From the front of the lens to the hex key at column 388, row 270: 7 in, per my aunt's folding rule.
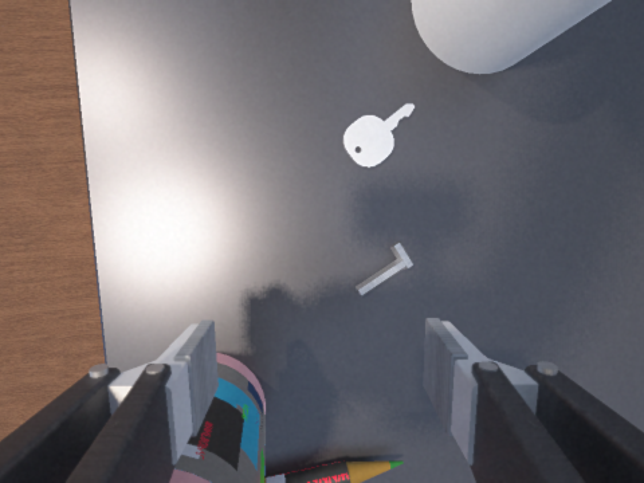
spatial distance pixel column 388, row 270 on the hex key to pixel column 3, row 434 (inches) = 33
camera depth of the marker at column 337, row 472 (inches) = 7
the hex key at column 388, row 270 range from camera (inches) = 7
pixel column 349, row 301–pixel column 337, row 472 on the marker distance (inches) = 3
